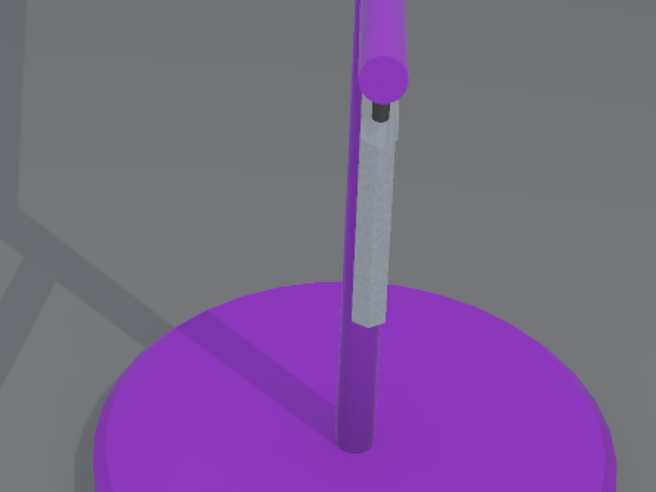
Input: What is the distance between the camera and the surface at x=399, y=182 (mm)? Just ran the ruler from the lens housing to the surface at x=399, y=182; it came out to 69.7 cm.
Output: The depth is 697 mm.
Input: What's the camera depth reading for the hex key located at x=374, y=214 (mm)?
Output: It's 414 mm away.
